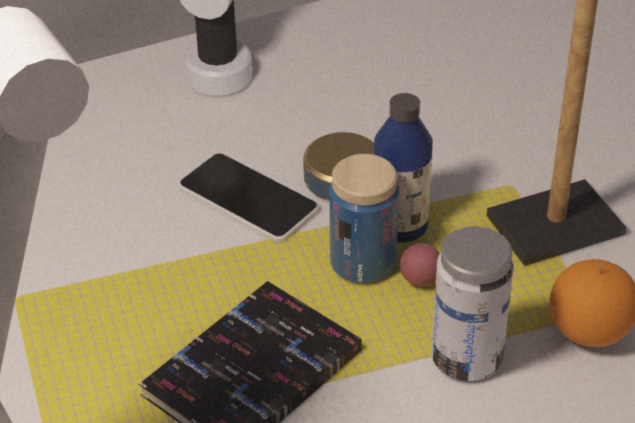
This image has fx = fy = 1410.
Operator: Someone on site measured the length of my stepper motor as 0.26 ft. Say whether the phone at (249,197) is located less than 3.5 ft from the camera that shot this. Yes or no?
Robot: no
